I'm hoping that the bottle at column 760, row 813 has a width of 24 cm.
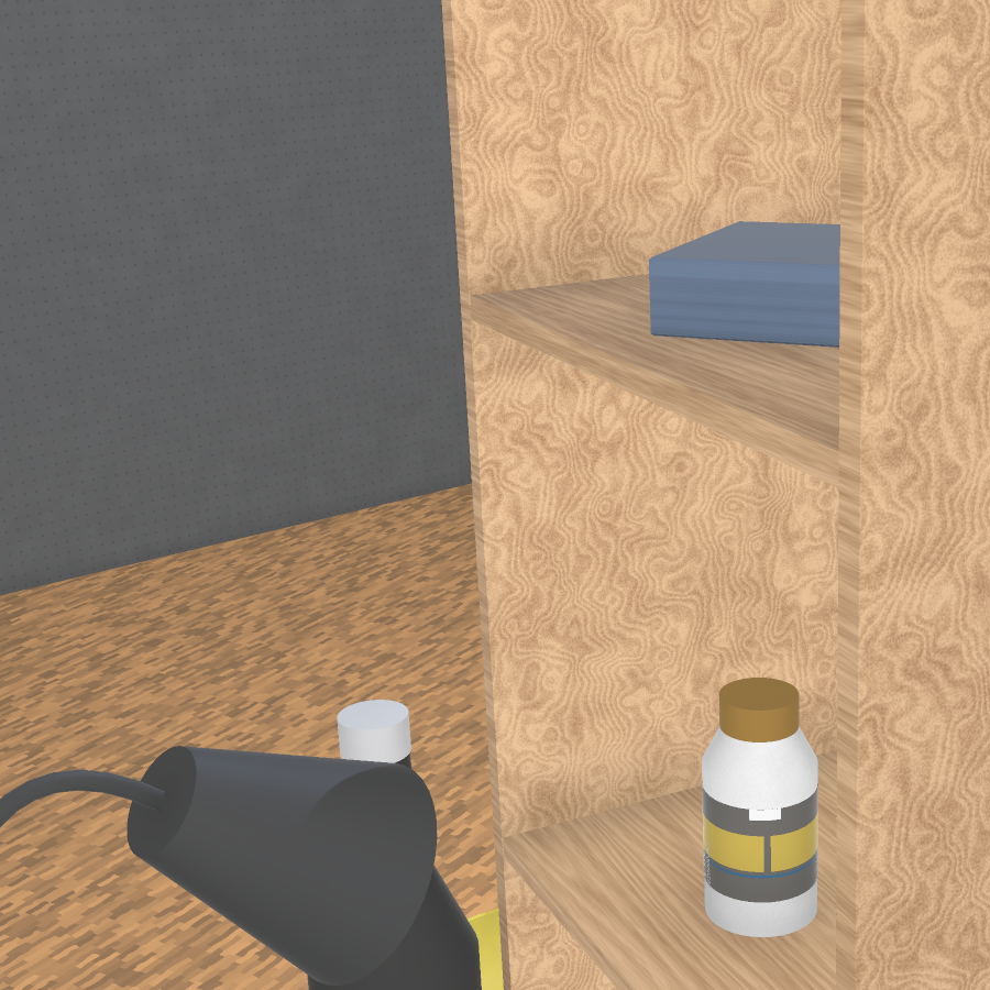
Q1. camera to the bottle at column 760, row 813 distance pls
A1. About 62.5 cm

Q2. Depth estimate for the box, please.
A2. About 54.8 cm

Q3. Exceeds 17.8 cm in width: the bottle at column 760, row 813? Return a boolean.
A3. False

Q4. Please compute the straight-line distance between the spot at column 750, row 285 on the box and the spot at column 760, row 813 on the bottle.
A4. About 20.2 cm

